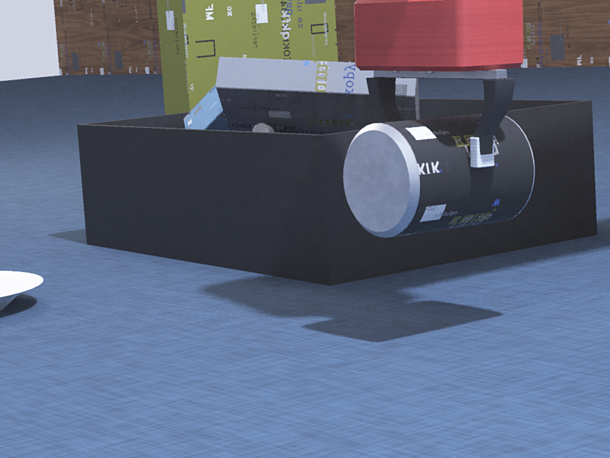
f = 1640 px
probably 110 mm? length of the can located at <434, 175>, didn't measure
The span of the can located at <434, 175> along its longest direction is 126 mm.
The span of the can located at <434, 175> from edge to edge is 72 mm.
